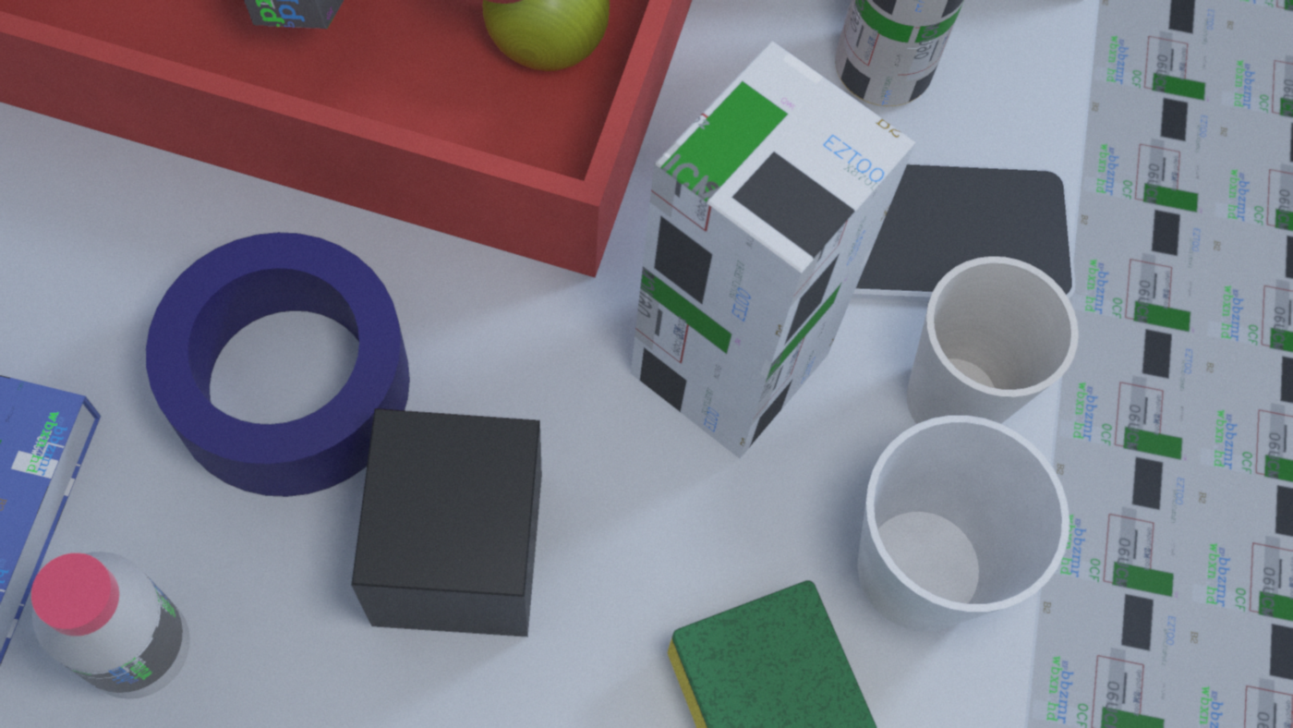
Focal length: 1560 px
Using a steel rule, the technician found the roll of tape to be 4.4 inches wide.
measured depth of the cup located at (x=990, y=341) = 29.4 inches
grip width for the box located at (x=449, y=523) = 2.9 inches
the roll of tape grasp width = 4.4 inches
